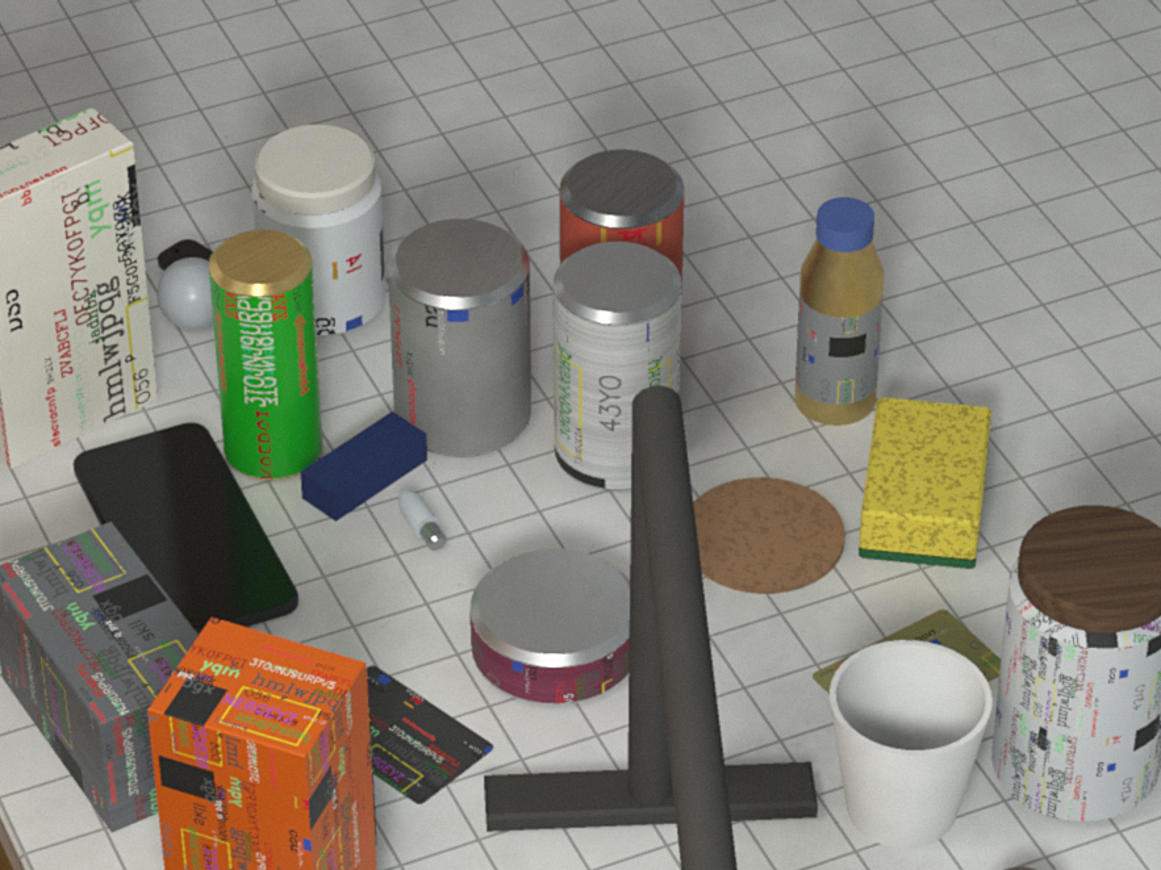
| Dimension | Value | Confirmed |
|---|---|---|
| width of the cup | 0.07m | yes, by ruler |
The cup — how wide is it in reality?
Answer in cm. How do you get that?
True span = 7.0 cm (given)
There's nothing to calculate: the width is 7.0 cm.
